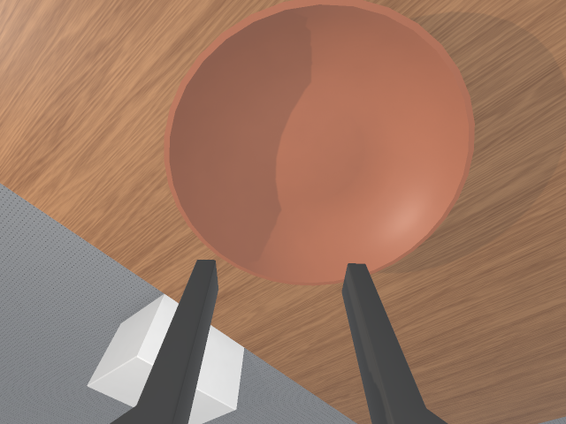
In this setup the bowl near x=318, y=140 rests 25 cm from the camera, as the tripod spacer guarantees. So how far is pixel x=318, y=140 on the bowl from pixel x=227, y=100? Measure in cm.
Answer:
8 cm
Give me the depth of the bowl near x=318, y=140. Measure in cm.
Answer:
25 cm
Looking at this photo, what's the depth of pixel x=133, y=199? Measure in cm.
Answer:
29 cm
